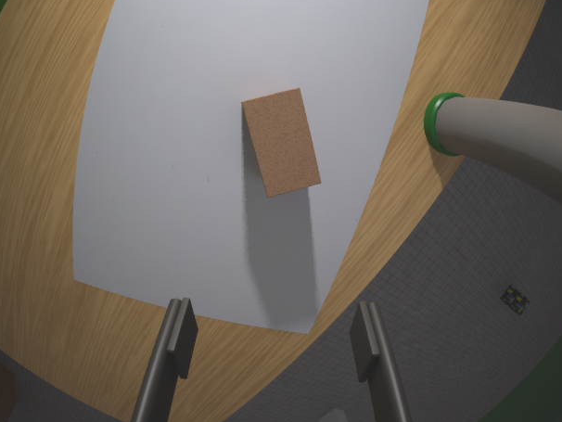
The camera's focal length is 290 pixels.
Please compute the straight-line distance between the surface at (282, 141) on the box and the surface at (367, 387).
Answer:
About 213.1 centimetres.
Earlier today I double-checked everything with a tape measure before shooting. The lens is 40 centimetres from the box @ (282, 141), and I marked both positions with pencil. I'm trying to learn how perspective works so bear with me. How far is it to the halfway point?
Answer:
20 centimetres.
